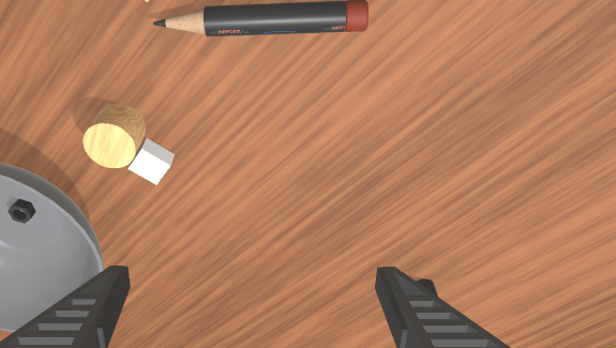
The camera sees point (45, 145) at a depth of 326 mm.
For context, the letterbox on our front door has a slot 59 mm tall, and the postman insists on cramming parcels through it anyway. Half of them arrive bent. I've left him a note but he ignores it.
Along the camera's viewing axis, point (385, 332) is 454 mm out.
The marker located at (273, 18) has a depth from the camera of 266 mm.
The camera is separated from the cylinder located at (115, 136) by 293 mm.
